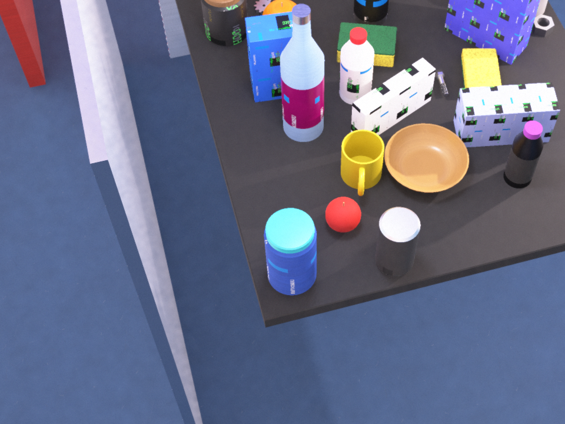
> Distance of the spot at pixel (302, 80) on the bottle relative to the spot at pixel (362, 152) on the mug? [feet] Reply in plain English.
I get 0.6 ft.
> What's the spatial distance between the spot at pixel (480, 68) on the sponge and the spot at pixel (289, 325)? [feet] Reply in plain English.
Looks like 3.1 ft.
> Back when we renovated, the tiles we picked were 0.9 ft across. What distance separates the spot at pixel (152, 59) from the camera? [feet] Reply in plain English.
Looks like 9.5 ft.
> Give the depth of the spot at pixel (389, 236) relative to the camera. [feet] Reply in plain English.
About 4.7 ft from the camera.
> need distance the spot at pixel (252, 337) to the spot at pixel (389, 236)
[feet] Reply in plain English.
3.3 ft
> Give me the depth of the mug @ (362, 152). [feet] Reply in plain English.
Its depth is about 5.5 ft.
